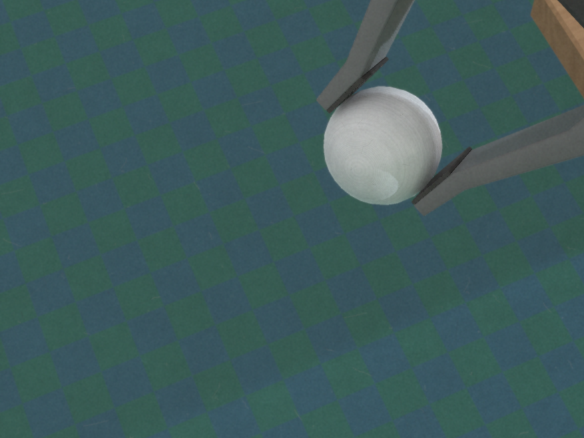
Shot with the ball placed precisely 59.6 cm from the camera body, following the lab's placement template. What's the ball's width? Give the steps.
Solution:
Depth ≈ 59.6 cm (given)
Opposite edges: (327, 127), (438, 164)
Span in the image = √((438 − 327)² + (164 − 127)²) = 117 px
Focal length ≈ 1220 px
Actual span = depth × span in the image / focal length = 59.6 × 117 / 1220 = 5.7 cm
